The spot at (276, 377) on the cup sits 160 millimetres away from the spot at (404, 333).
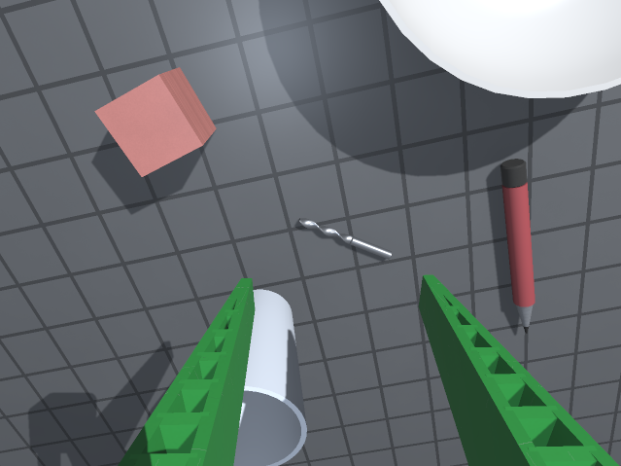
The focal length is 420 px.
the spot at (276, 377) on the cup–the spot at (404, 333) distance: 160 millimetres
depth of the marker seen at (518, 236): 318 millimetres
